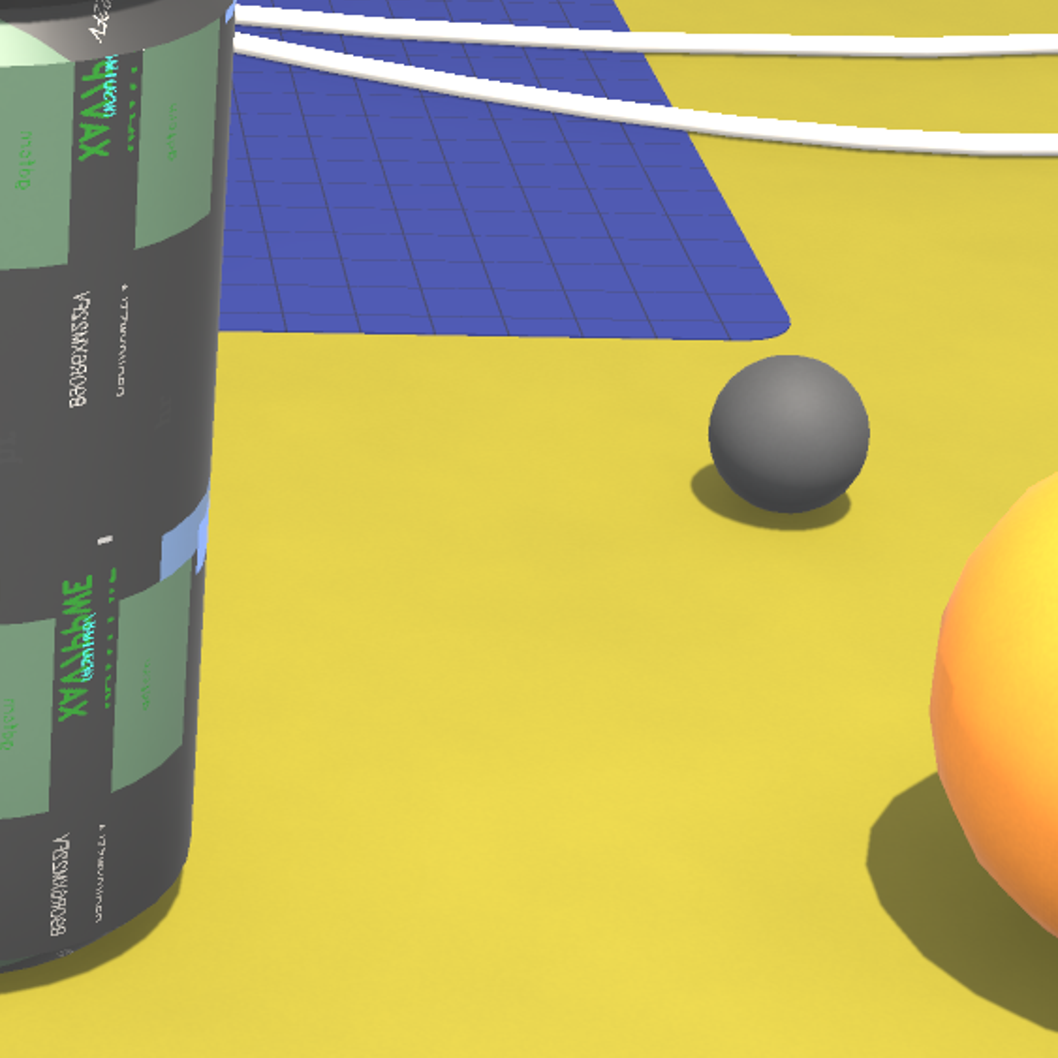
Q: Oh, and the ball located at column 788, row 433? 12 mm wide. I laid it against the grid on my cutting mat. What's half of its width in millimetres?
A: 6 mm
